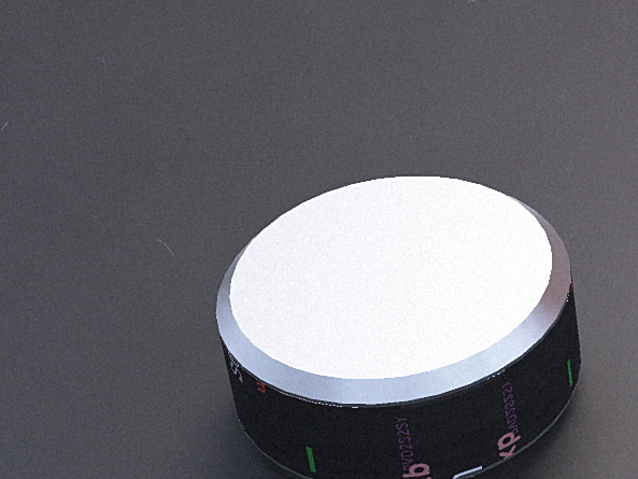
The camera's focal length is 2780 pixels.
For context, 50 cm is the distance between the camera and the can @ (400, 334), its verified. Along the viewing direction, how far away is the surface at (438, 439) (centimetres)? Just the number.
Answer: 49.6
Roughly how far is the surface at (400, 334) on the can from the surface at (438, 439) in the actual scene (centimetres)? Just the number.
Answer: 2
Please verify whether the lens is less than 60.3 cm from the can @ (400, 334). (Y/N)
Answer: Y.
